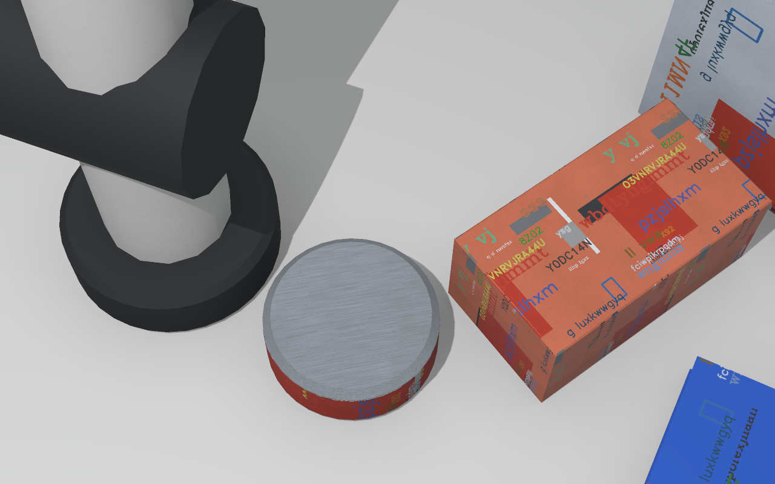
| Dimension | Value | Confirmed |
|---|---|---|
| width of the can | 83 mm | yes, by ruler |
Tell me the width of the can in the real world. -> 83 mm
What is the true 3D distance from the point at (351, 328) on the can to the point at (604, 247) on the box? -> 124 mm
